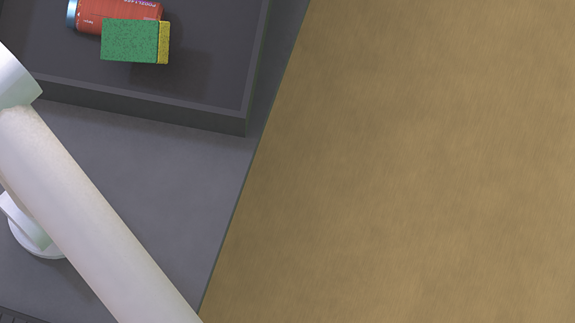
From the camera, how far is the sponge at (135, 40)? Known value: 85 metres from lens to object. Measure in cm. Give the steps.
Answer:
85 metres can't be right, so I'll go by the picture.
Real size ~ 9.9 cm
Opposite edges: (101, 38), (169, 42)
Size in pixels = sqrt((169 - 101)**2 + (42 - 38)**2) = 68 px
Focal length ~ 1850 px
Depth = focal length * real size / size in pixels = 1850 * 9.9 / 68 = 269.3 cm
